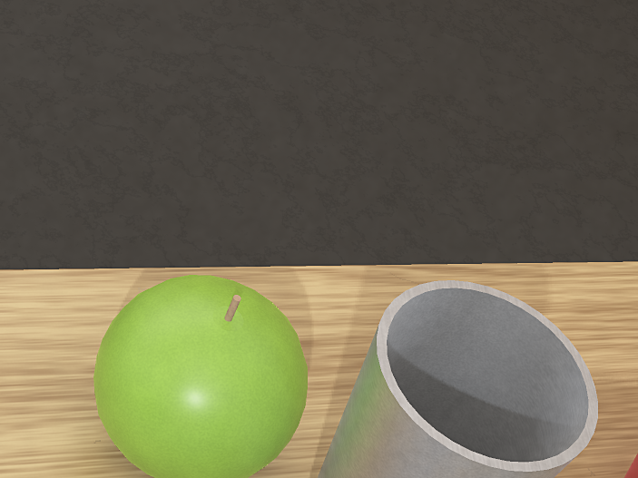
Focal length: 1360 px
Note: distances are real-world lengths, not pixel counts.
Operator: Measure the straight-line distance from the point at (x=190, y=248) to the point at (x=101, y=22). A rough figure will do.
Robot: Approx. 19 inches
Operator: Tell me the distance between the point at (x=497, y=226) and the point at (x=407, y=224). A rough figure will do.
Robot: Approx. 6 inches
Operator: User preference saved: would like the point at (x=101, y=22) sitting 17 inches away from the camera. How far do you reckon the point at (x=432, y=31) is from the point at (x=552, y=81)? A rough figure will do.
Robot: Approx. 9 inches
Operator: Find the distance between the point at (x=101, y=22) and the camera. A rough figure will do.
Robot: Approx. 85 inches
